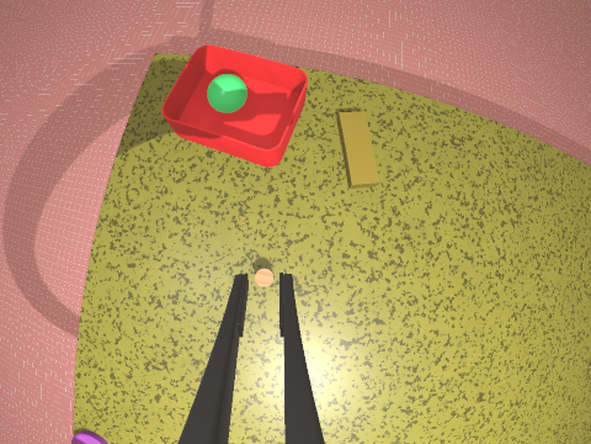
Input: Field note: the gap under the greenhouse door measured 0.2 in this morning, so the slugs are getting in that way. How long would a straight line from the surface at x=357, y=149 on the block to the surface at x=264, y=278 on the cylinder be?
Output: 9.7 in
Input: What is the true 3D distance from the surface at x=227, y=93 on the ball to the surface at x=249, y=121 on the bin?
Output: 2.8 in
